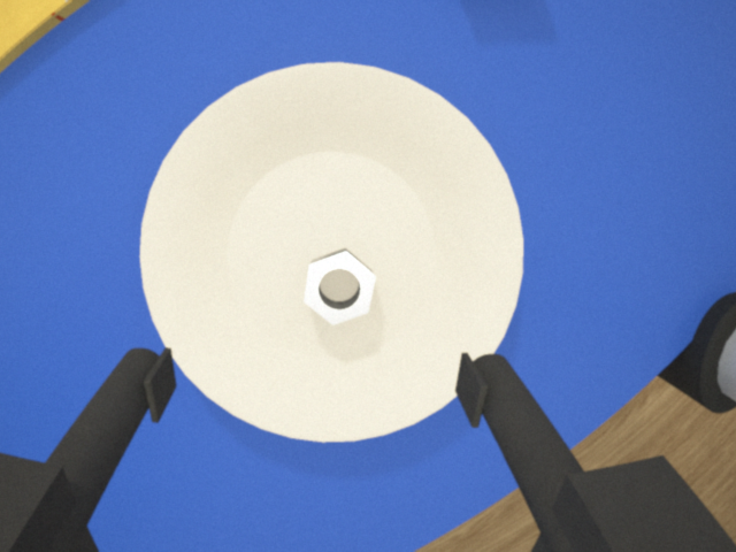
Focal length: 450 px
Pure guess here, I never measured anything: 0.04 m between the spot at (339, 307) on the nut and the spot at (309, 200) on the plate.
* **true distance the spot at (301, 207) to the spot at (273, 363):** 0.09 m
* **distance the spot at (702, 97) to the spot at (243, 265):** 0.32 m
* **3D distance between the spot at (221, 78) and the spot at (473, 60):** 0.14 m
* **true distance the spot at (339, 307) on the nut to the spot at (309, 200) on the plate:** 0.06 m
